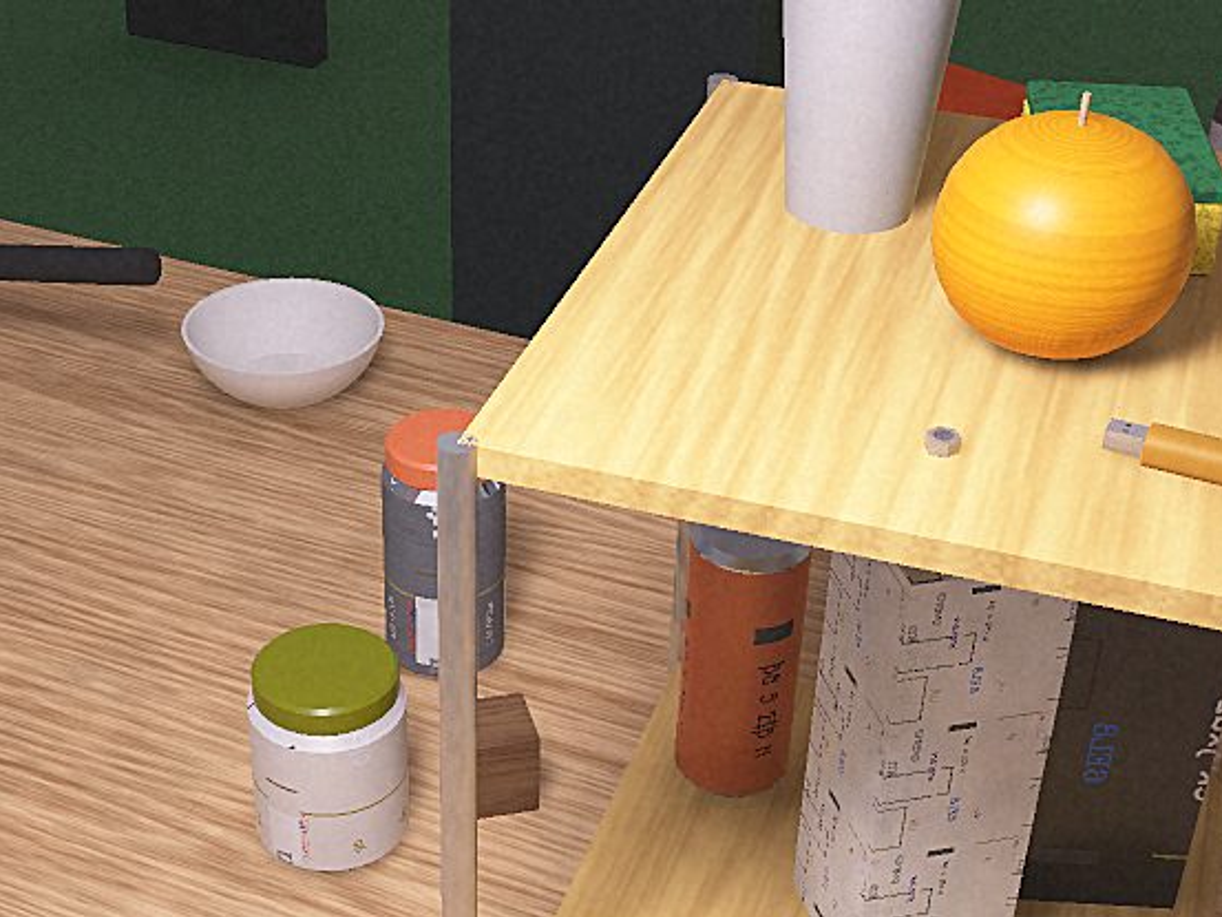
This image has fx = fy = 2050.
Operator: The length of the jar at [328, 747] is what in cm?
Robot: roughly 10.8cm
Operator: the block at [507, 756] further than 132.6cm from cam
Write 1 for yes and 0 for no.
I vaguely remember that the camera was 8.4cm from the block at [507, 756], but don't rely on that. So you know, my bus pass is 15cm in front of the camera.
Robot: 0
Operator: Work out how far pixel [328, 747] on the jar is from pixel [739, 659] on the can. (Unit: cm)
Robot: roughly 18.3cm
